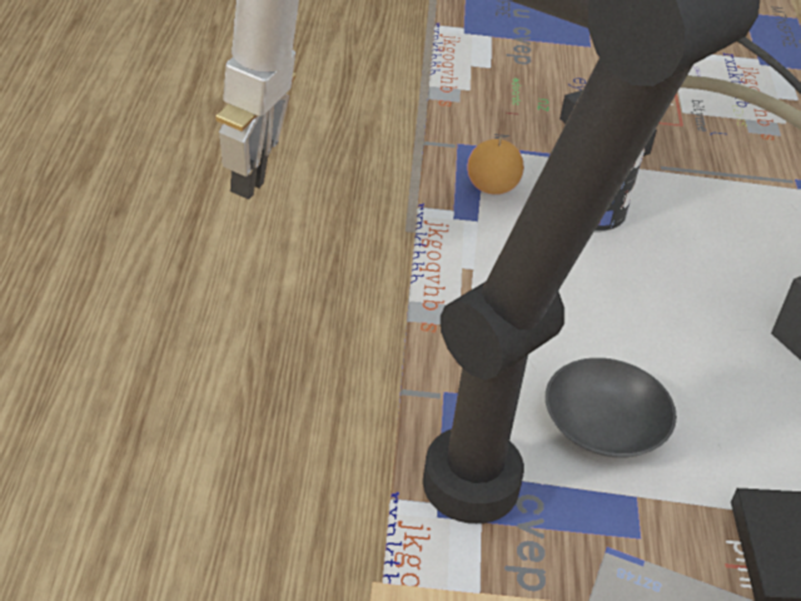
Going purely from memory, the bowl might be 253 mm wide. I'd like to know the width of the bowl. 113 mm
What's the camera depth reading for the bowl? 1032 mm
